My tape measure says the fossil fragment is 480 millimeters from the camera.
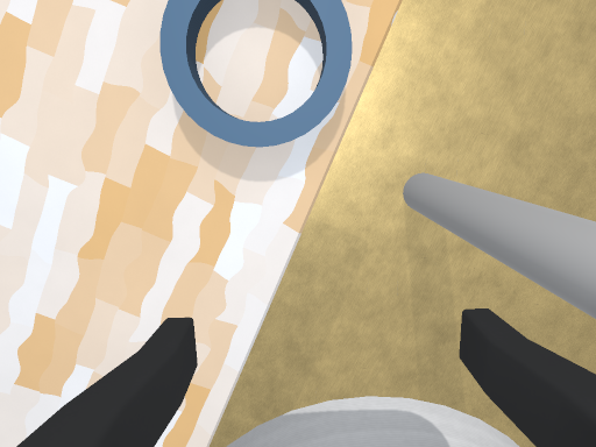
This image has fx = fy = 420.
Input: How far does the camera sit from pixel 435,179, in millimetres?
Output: Estimated at 853 millimeters.
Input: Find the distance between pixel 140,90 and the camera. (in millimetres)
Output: Its depth is about 250 millimeters.
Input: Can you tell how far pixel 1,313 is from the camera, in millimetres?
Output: Maybe 278 millimeters.
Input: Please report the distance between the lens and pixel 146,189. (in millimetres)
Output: Looks like 263 millimeters.
